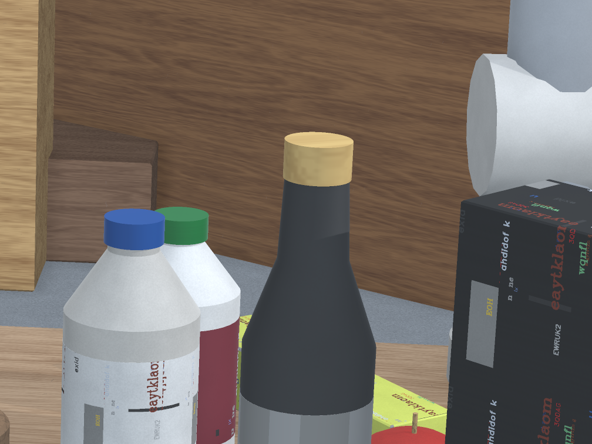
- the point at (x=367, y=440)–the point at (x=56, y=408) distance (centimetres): 34.8
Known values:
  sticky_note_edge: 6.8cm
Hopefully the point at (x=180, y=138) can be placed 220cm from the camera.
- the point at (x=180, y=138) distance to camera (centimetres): 448.7
